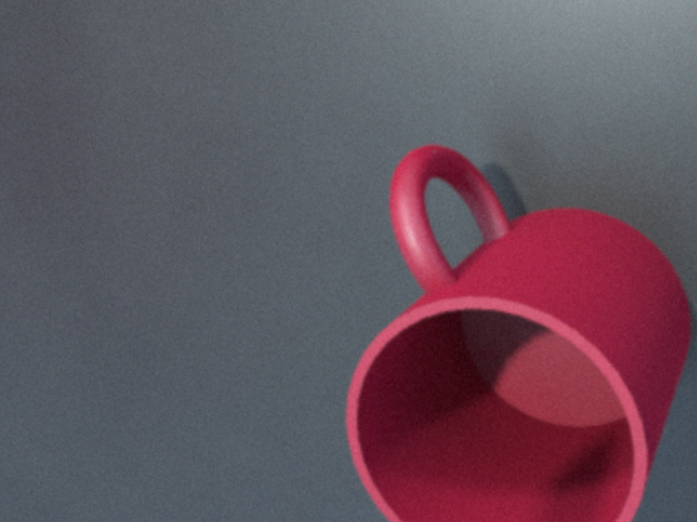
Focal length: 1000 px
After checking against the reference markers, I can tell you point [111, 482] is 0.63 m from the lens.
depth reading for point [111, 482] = 0.63 m
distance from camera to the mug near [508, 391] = 0.492 m
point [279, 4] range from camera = 0.493 m
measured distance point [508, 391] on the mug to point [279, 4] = 0.221 m
